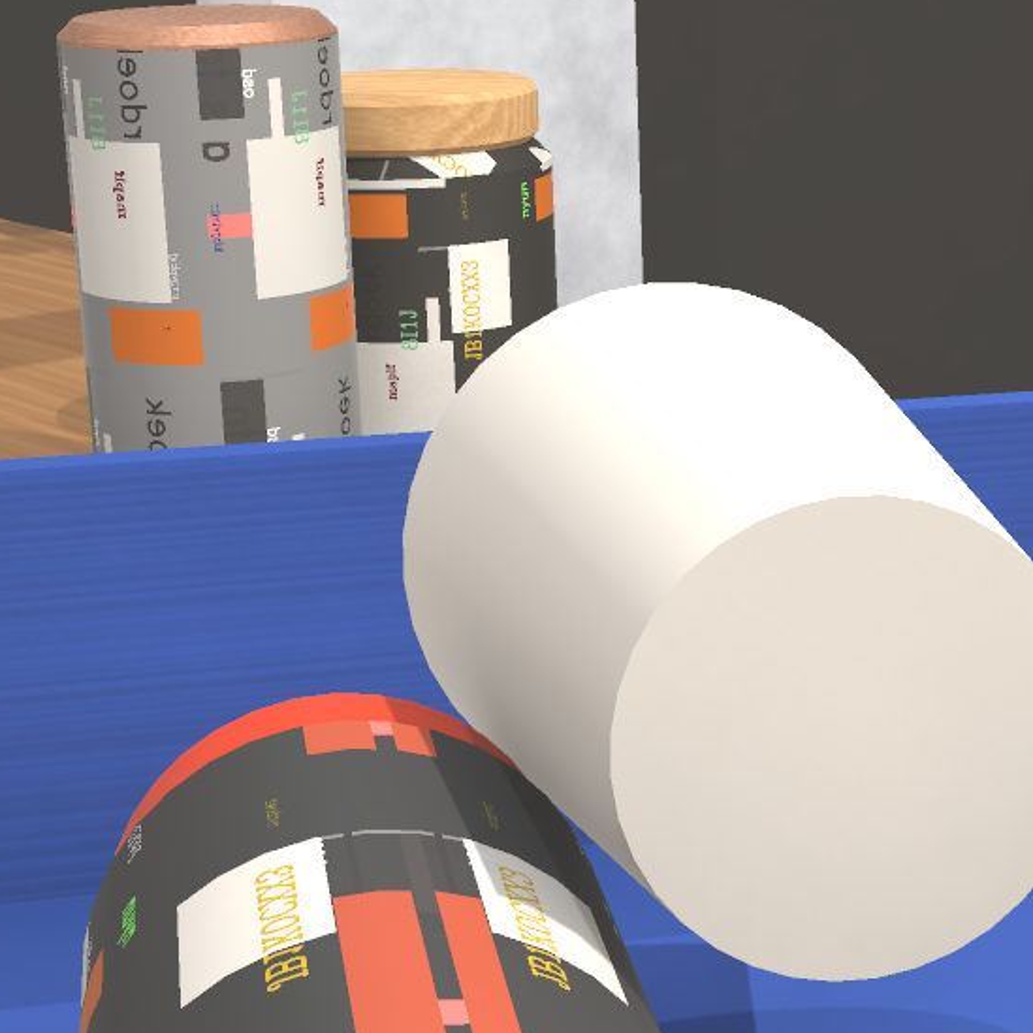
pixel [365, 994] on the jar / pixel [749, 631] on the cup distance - 0.058 m.
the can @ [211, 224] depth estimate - 0.63 m.
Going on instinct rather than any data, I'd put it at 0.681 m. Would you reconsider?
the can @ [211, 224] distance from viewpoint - 0.63 m.
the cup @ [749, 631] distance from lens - 0.288 m.
